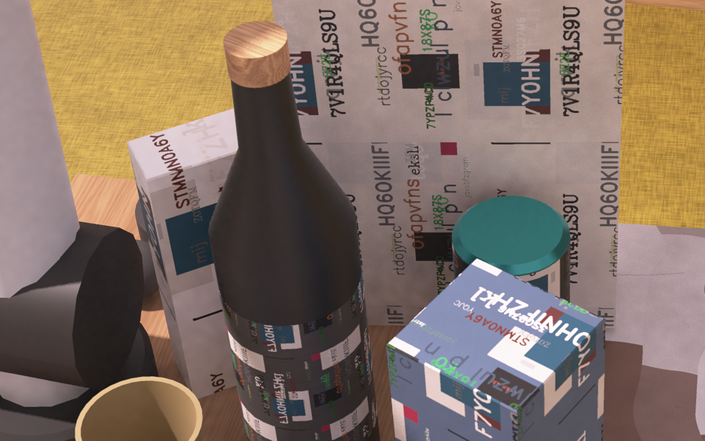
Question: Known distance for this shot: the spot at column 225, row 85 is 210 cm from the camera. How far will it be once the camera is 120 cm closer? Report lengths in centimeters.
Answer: 90 cm

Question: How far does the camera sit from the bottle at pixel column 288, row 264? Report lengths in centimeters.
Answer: Roughly 75.1 cm

